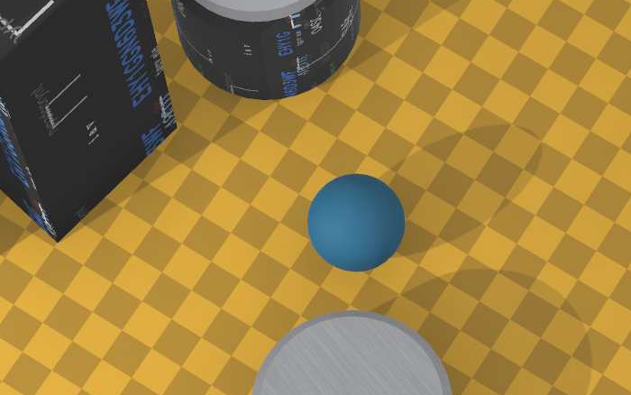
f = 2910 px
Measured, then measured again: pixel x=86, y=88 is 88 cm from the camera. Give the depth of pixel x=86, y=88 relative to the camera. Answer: 88 cm.
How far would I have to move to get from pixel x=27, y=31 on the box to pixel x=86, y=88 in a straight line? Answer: 6.5 cm.
